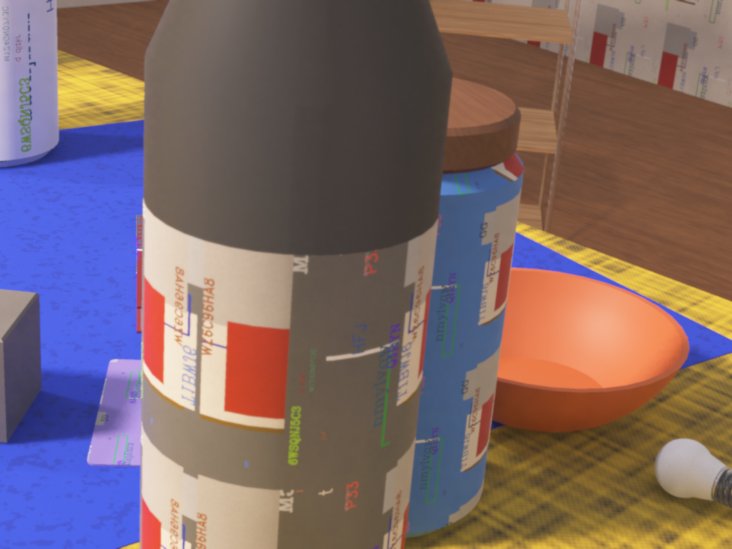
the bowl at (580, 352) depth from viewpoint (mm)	592
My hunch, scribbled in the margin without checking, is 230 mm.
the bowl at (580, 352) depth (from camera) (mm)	592
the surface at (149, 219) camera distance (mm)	324
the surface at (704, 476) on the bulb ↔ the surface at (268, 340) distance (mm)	238
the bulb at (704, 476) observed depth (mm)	489
